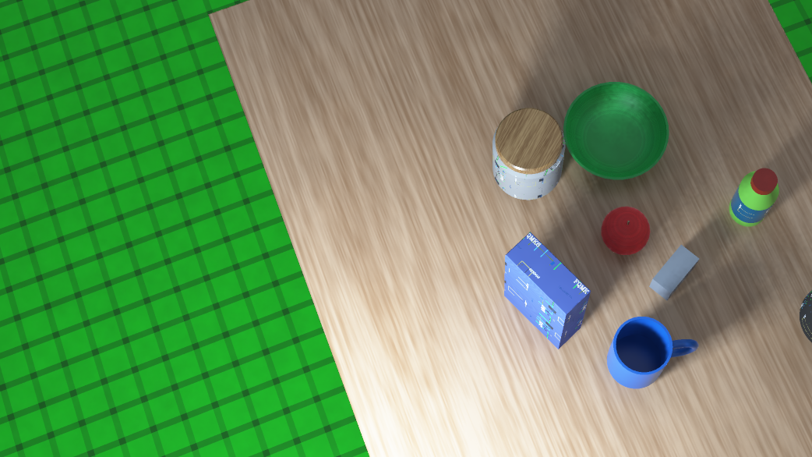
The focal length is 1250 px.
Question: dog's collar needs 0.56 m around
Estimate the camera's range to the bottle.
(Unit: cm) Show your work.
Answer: Actual size ≈ 4.6 cm
Endpoints: (738, 186), (771, 207)
Size in pixels = √((771 − 738)² + (207 − 186)²) = 39 px
Distance from the camera = focal length × actual size ÷ size in pixels = 1250 × 4.6 ÷ 39 = 147.4 cm
